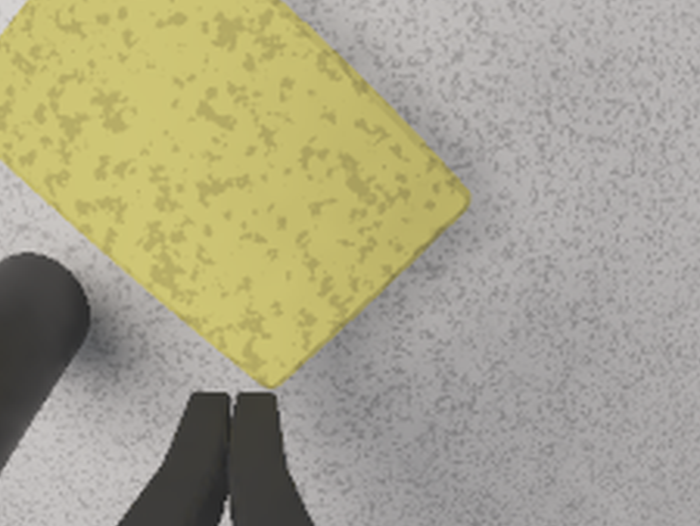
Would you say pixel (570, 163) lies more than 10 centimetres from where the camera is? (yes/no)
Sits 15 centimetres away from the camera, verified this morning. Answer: yes
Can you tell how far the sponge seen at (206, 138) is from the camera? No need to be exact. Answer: That's 10 centimetres.
